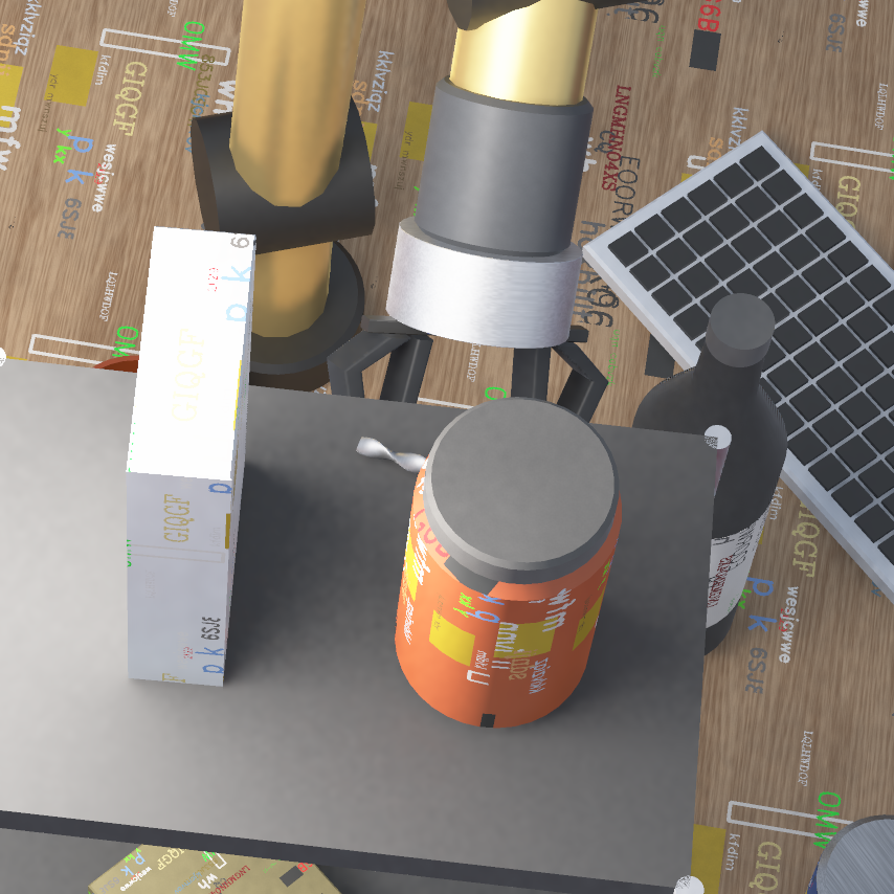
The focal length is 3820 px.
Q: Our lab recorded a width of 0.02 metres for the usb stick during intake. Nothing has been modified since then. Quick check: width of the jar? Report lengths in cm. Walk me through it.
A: Depth: about 132.6 cm
Endpoints: (407, 538), (606, 586)
Span in the image = sqrt((606 - 407)^2 + (586 - 538)^2) = 205 px
Real span = depth * span in the image / focal length = 132.6 * 205 / 3820 = 7.1 cm
